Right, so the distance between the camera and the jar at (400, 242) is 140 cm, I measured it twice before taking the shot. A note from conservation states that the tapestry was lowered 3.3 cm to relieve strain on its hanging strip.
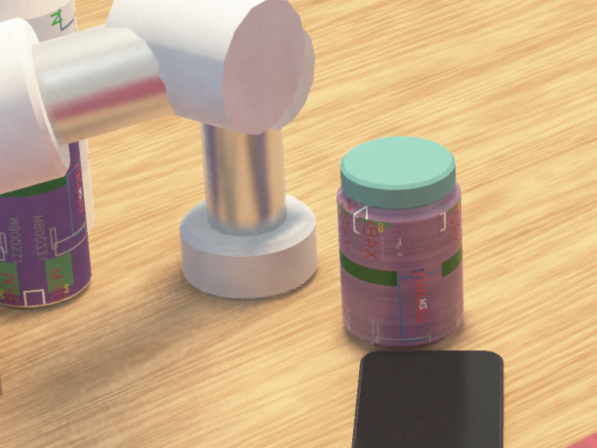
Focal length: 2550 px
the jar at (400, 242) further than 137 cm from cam yep
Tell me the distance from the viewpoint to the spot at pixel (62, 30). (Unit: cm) 151.1 cm
